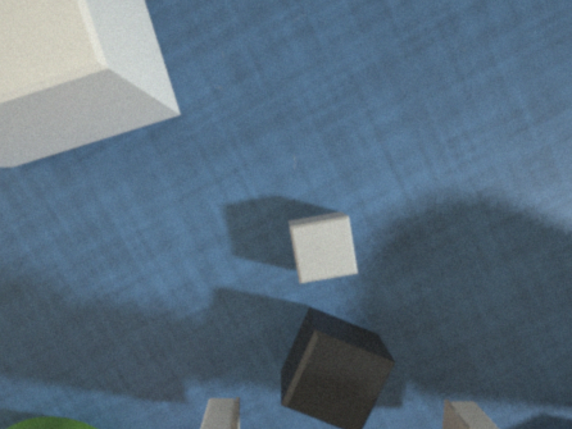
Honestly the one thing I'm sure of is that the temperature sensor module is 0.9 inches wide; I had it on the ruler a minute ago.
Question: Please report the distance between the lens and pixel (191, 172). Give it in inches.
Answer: 5.8 inches.

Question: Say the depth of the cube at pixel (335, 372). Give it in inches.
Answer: 5 inches.

